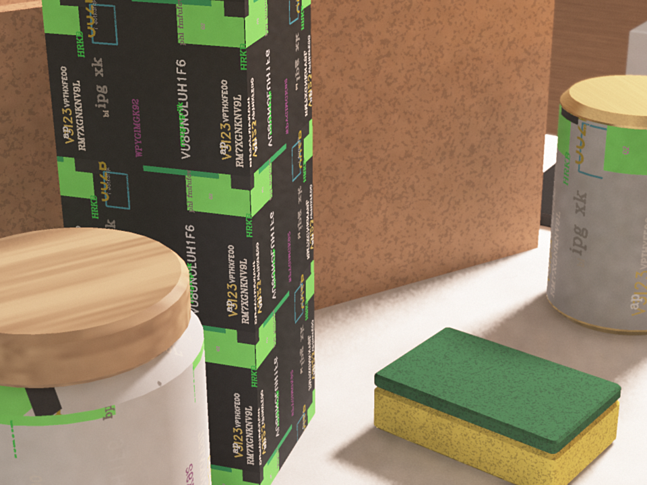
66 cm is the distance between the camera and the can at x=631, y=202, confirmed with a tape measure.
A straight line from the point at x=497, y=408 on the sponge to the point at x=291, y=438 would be 9.7 cm long.
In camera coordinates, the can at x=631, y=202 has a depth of 66 cm.
